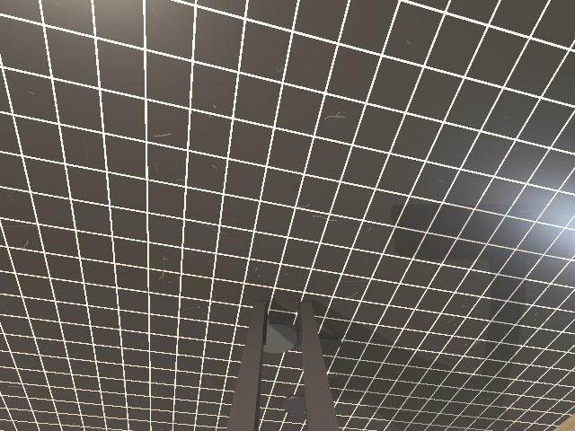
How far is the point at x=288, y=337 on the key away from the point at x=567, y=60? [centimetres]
17.4 centimeters
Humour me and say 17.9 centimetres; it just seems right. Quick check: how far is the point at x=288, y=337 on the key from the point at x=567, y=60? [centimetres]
17.4 centimeters
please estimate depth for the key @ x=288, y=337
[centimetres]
16.2 centimeters
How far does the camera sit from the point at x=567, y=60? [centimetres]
10.1 centimeters
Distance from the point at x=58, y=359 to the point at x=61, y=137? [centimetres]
14.6 centimeters
